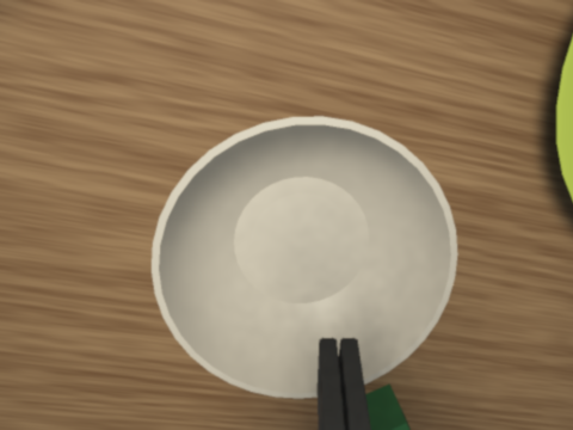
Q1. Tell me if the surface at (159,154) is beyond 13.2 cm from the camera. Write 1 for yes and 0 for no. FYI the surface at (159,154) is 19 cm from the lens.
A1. 1

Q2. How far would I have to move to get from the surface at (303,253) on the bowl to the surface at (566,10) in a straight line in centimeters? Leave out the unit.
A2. 17.4

